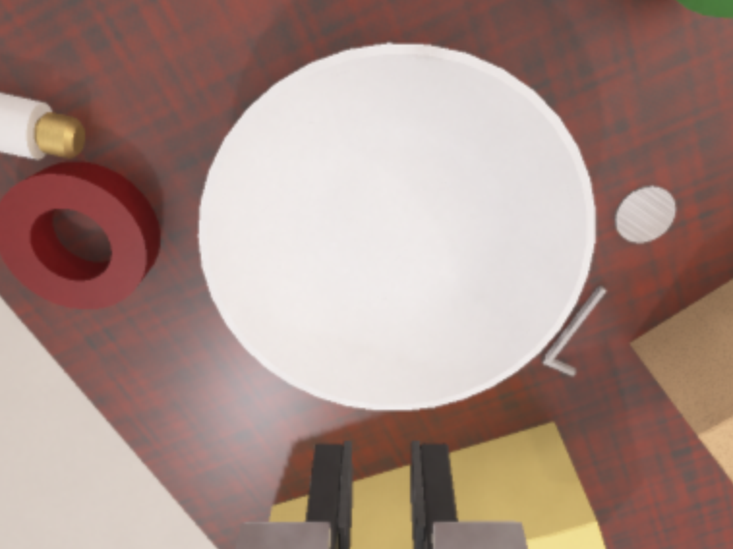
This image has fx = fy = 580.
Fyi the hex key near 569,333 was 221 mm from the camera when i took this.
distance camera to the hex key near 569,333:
221 mm
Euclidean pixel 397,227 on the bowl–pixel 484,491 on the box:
112 mm
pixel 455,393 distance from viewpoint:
205 mm
